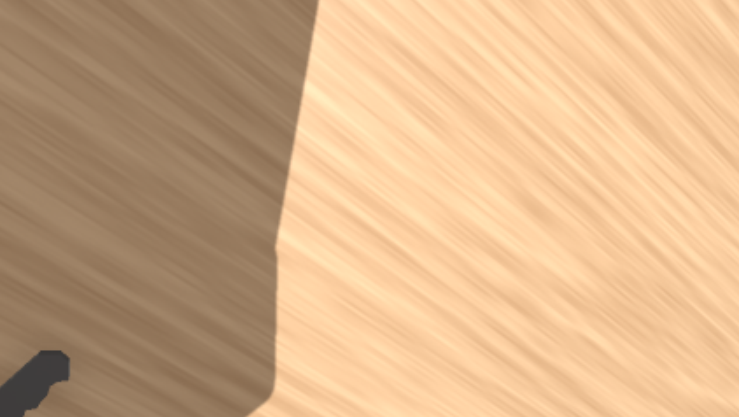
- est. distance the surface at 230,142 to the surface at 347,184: 3.1 centimeters
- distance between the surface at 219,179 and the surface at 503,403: 10.3 centimeters
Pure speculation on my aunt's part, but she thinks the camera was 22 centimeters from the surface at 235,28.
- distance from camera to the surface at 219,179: 15.2 centimeters
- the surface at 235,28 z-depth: 14.8 centimeters
